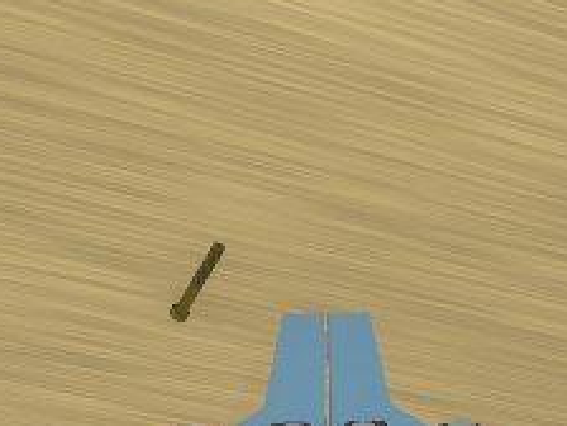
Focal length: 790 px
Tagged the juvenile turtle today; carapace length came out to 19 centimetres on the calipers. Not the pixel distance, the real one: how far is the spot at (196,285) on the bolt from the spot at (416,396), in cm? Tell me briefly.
My estimate is 6.5 cm.
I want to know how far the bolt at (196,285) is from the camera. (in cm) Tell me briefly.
I'd estimate 18.6 cm.
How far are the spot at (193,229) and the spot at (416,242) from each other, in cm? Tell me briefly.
Around 5.2 cm, point to point.
